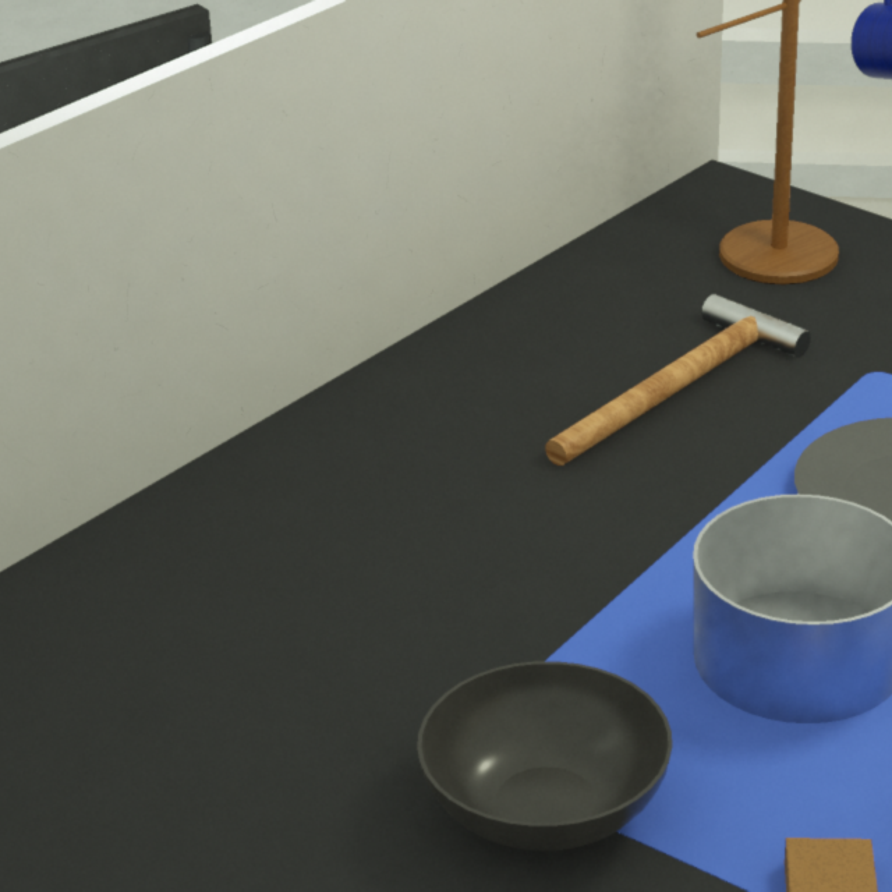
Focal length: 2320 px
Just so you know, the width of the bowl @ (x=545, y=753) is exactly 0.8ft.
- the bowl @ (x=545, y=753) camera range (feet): 7.7
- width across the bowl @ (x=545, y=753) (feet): 0.8
